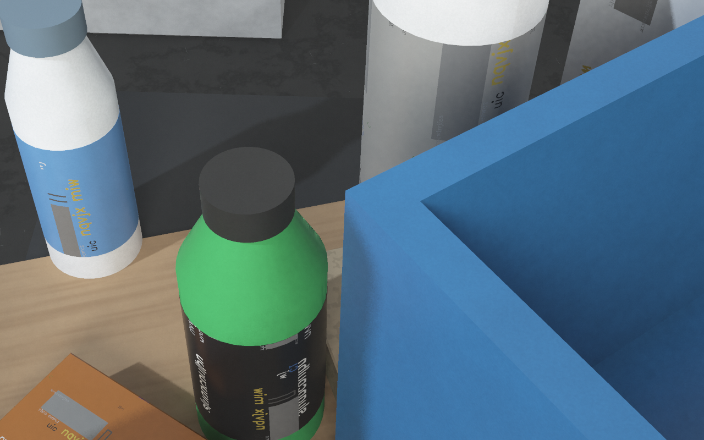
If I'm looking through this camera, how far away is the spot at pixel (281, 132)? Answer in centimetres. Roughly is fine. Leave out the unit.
53
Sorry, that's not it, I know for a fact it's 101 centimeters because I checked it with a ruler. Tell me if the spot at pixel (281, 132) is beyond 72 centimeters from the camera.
yes
